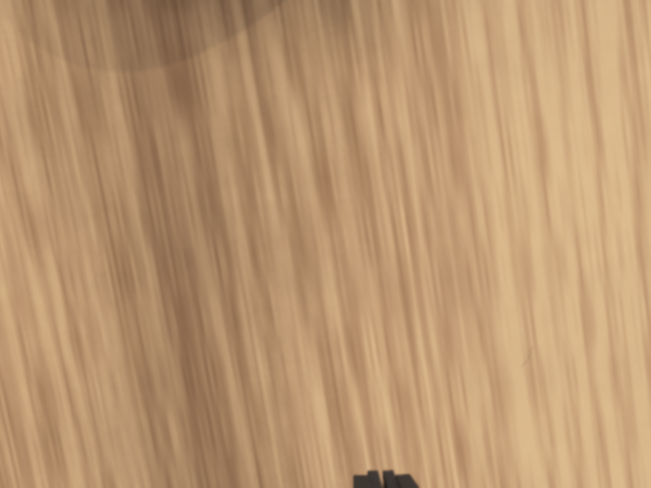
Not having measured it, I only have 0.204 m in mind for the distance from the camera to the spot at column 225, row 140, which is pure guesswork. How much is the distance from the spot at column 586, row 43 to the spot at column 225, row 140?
0.107 m

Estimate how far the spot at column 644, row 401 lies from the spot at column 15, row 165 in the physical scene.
0.203 m

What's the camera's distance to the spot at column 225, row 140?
0.138 m

